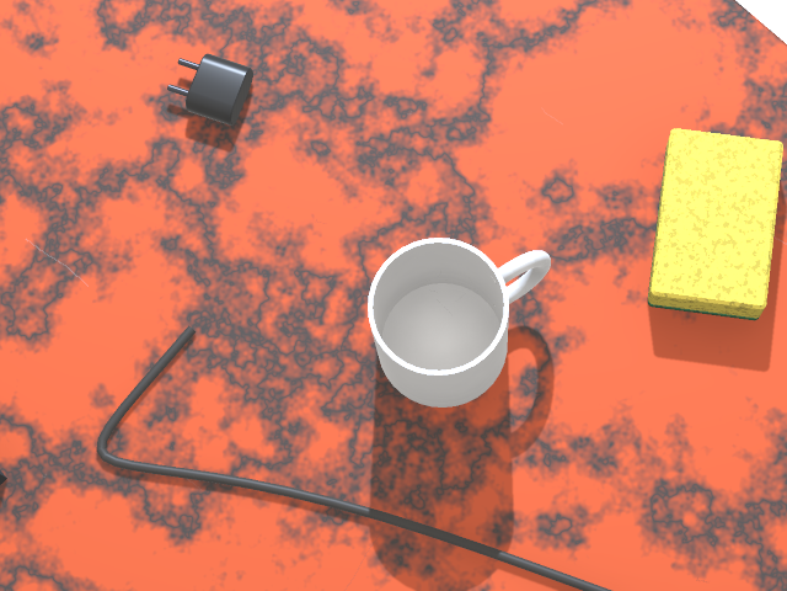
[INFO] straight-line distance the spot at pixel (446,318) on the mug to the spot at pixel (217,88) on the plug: 0.7 ft
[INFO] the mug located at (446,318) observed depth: 4.1 ft
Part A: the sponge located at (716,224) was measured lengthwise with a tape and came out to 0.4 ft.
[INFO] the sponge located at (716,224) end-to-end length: 0.4 ft
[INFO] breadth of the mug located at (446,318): 0.3 ft
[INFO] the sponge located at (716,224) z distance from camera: 4.3 ft
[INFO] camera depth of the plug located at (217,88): 4.5 ft
